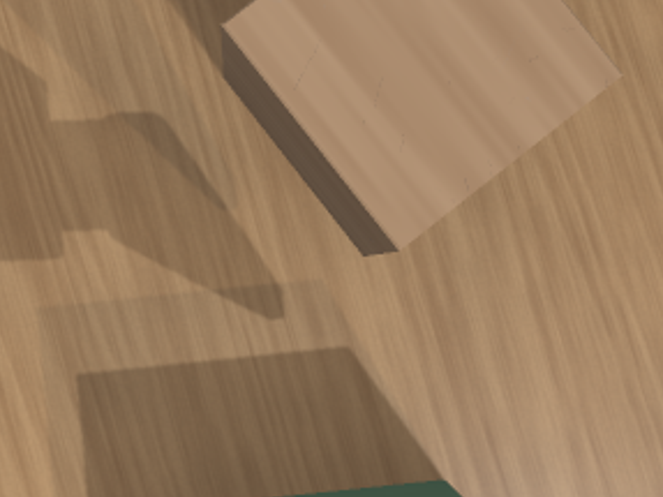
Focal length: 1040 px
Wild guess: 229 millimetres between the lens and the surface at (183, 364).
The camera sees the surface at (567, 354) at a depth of 209 millimetres.
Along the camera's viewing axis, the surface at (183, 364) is 202 millimetres out.
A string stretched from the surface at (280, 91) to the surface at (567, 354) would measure 85 millimetres.
